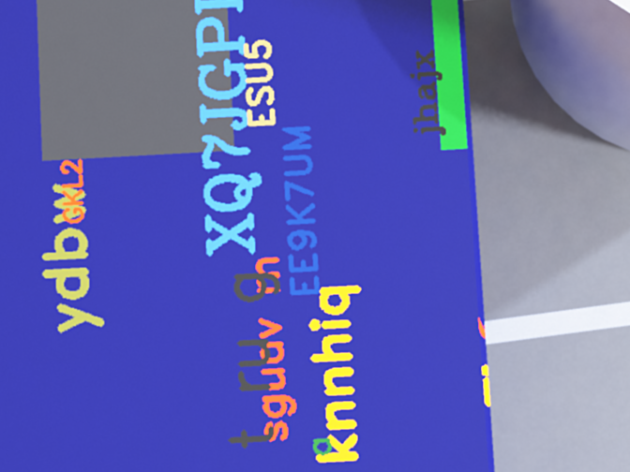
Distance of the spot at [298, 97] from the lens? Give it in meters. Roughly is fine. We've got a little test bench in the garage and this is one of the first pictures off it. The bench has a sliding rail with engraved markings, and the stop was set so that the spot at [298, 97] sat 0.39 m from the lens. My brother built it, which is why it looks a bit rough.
0.39 m.
